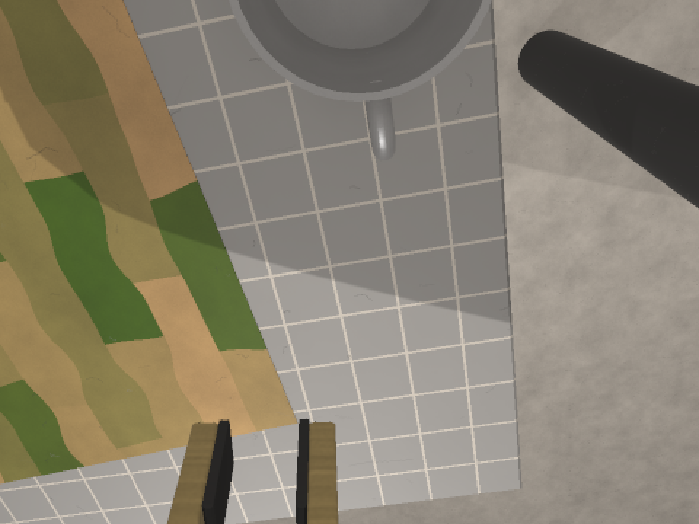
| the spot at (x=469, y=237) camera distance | 14 inches |
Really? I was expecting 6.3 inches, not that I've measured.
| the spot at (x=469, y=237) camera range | 14 inches |
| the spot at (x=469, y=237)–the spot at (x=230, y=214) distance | 5.7 inches |
